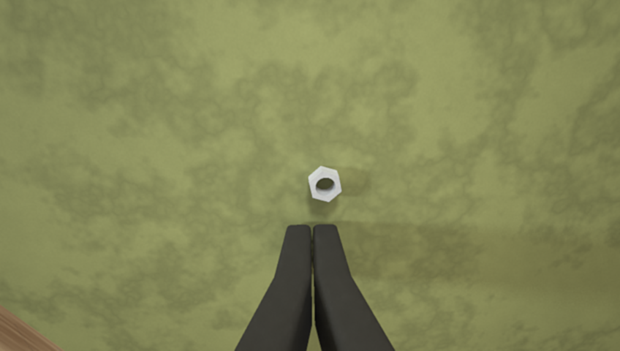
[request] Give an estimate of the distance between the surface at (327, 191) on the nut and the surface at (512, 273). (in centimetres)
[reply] 8.5 cm
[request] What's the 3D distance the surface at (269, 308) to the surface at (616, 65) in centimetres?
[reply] 12.4 cm
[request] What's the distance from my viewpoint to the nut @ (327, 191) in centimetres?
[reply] 10.1 cm
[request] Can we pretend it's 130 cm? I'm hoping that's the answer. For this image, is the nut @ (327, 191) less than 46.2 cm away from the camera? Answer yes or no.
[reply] Yes
